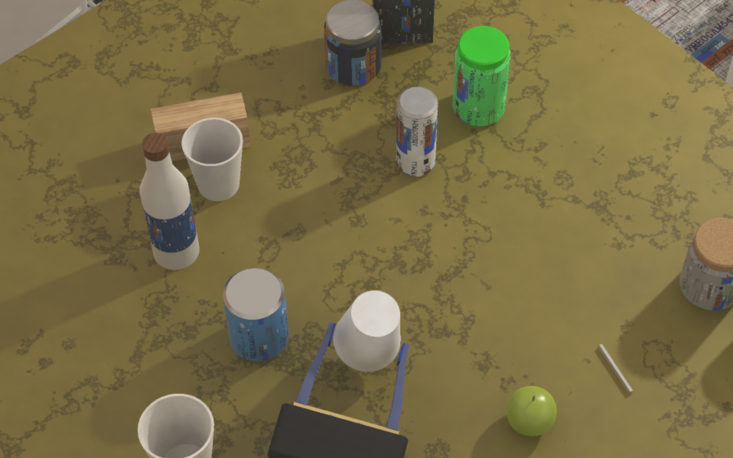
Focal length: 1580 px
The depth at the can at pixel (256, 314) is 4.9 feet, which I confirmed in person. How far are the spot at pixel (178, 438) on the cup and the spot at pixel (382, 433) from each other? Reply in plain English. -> Measured point to point, the spot at pixel (178, 438) on the cup and the spot at pixel (382, 433) are 0.7 feet apart.
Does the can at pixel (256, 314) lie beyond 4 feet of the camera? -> yes
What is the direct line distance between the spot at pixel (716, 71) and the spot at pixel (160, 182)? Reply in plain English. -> The Euclidean distance from the spot at pixel (716, 71) to the spot at pixel (160, 182) measures 4.5 feet.
